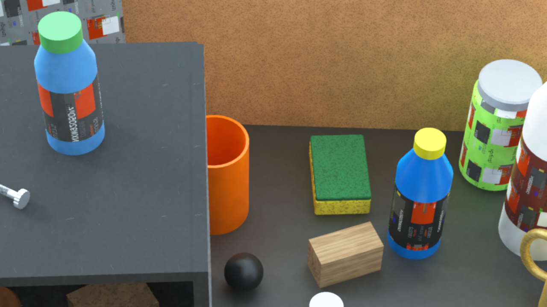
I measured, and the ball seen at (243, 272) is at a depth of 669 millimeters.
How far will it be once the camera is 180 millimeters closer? 489 millimeters
